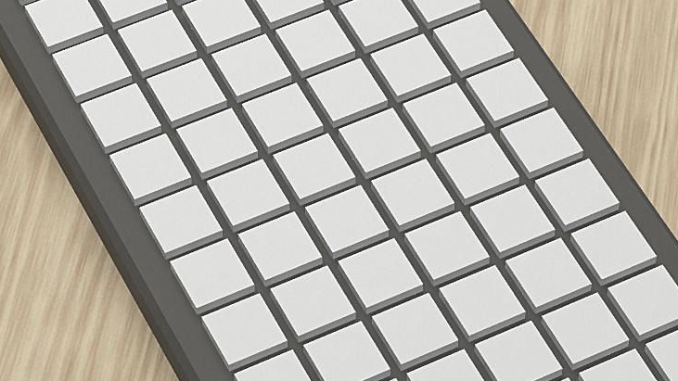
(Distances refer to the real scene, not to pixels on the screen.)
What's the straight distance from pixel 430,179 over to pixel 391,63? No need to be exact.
They're about 4 cm apart.
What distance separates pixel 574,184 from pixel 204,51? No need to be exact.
11 cm
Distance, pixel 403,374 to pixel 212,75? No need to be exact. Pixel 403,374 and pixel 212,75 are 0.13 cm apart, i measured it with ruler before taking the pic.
It looks closer to 11 cm, so I'd double-check that 0.13 cm.
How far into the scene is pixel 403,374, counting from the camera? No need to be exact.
70 cm.
